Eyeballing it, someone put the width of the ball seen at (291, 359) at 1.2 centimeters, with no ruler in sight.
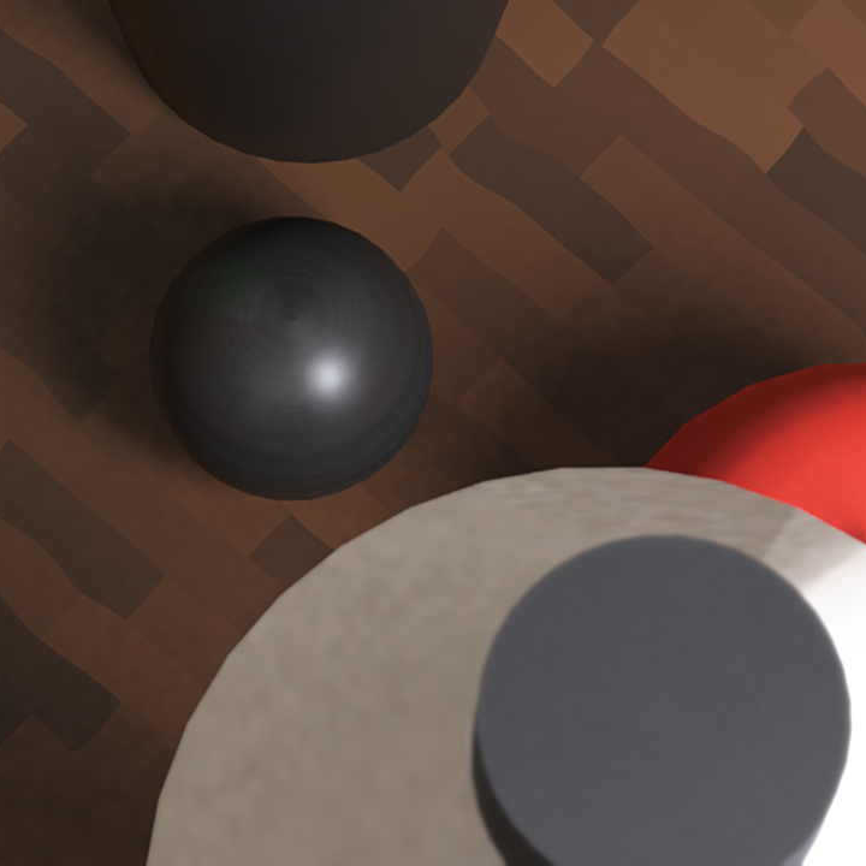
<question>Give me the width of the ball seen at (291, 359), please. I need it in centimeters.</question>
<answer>3.9</answer>
